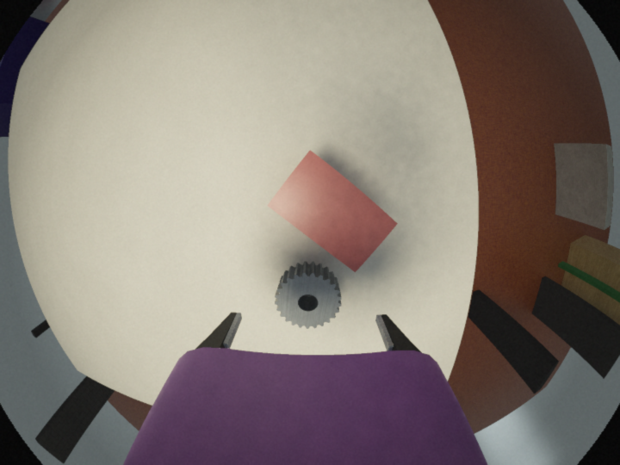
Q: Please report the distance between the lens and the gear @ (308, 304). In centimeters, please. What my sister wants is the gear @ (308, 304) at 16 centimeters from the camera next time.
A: 16.4
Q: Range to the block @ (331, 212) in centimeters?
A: 11.2
